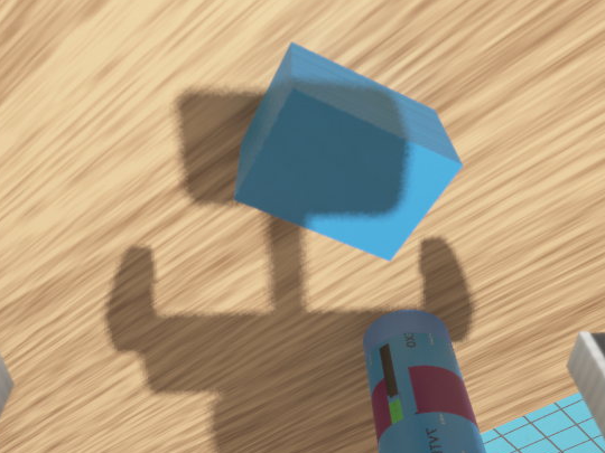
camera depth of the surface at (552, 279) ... 27 centimeters
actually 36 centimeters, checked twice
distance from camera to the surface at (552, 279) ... 36 centimeters
